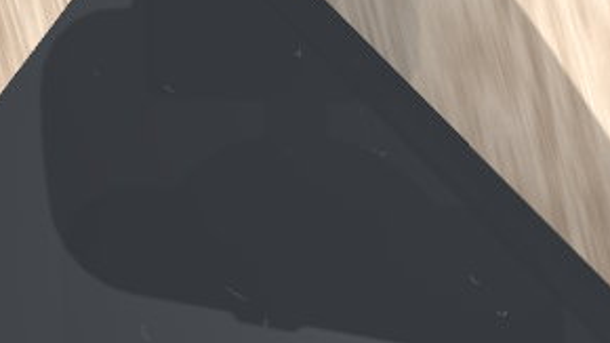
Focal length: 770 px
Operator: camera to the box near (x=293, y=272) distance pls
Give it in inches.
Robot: Around 8 inches.
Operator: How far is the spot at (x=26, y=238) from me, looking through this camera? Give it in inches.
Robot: Around 9 inches.
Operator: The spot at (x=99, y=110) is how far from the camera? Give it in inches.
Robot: Around 8.4 inches.
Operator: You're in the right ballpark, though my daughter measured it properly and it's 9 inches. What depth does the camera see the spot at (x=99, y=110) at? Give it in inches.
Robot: 9 inches.
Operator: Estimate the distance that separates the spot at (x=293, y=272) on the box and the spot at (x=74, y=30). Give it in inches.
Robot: Around 3.8 inches.
